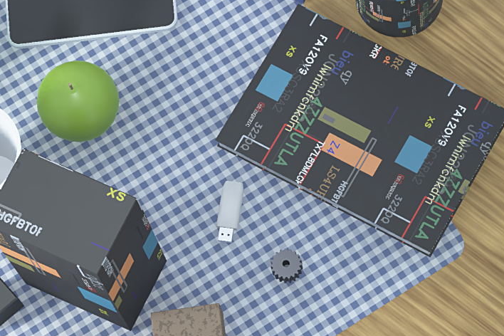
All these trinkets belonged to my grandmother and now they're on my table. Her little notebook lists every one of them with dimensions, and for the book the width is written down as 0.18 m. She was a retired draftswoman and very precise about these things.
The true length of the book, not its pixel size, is 0.26 m.
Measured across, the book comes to 0.18 m.
